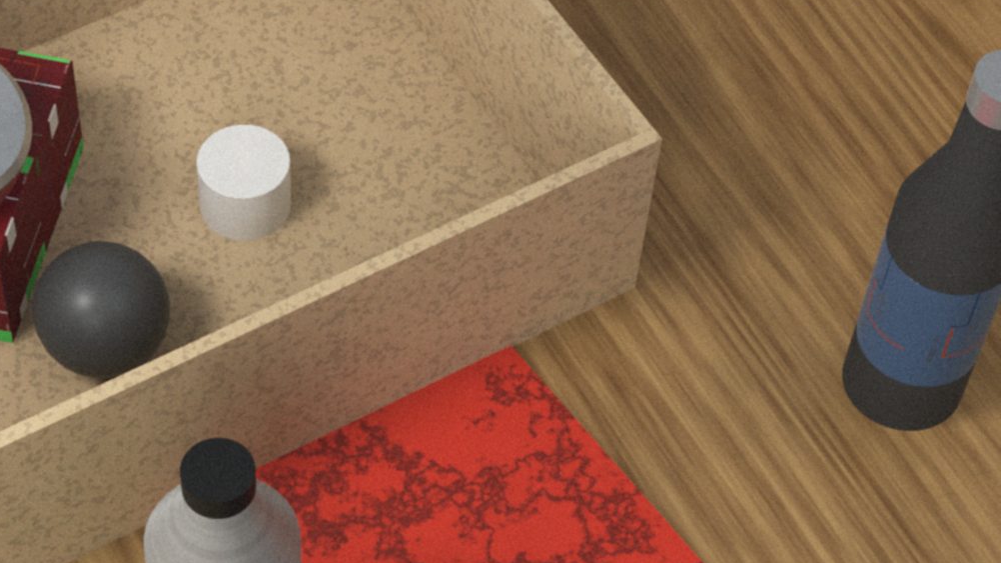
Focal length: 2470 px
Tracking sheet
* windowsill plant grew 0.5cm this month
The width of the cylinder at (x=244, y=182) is 4.6cm.
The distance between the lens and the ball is 116.8cm.
